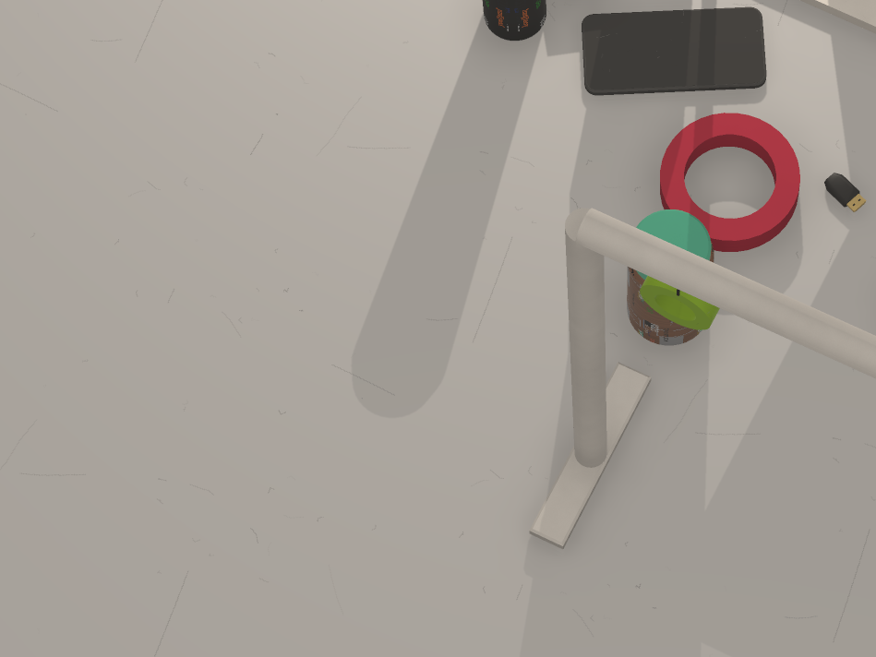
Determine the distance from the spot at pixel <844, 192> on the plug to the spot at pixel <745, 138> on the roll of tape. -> around 0.09 m
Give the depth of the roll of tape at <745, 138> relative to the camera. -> around 2.75 m
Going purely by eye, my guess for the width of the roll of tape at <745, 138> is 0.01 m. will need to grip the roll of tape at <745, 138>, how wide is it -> around 0.12 m
